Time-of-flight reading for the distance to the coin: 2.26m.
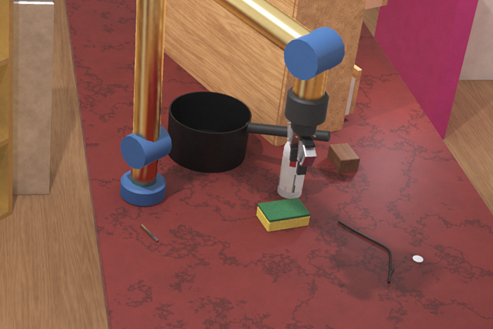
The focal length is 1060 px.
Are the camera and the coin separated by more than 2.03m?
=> Yes.
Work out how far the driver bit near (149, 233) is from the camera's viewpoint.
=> Approximately 2.24m.
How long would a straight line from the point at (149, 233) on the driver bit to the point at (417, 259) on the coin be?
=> Approximately 0.57m.
